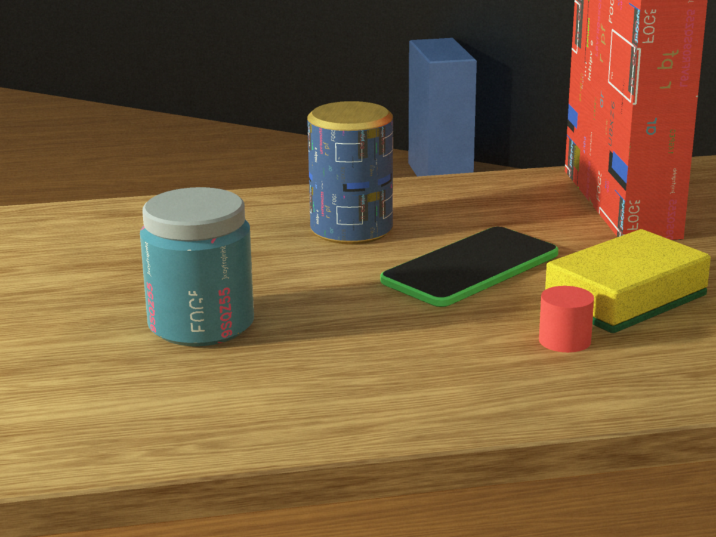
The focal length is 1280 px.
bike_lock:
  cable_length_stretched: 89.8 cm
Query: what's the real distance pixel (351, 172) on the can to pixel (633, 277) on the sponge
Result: roughly 26.2 cm
